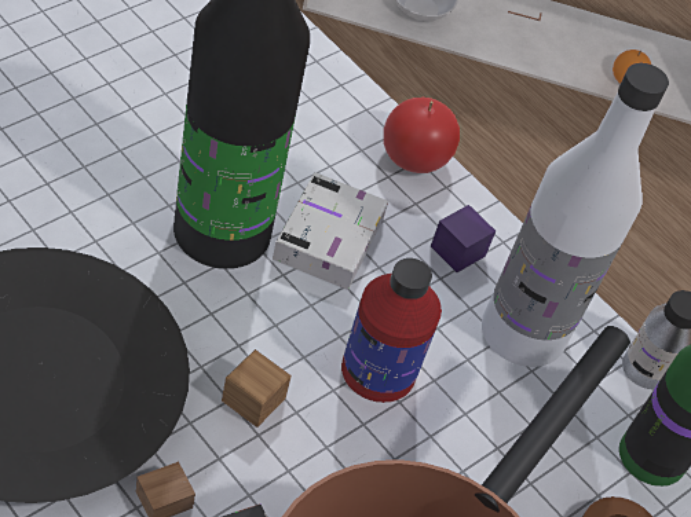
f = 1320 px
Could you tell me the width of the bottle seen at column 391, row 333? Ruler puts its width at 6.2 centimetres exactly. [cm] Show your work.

Actual size = 6.2 cm (as stated)
No estimate is needed, so the answer is 6.2 cm.
